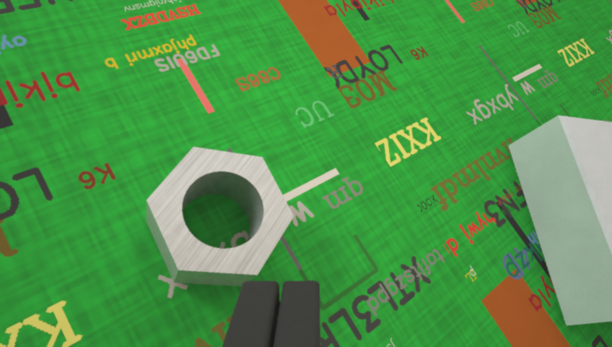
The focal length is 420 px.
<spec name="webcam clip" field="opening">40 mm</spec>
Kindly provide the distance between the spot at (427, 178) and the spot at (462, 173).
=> About 20 mm
